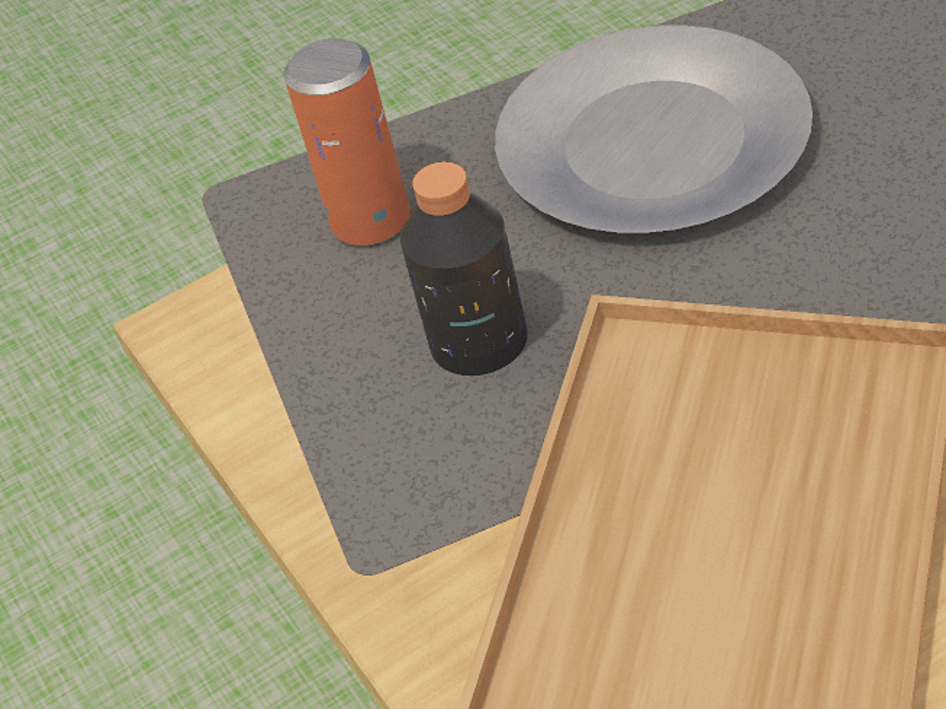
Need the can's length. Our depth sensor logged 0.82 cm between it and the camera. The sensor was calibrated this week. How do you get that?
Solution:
0.82 cm can't be right, so I'll go by the picture.
Depth ≈ 111.7 cm
Endpoints: (319, 40), (375, 244)
Span in the image = √((375 - 319)² + (244 - 40)²) = 212 px
Focal length ≈ 1790 px
True span = depth · span in the image / focal length = 111.7 · 212 / 1790 = 13.2 cm
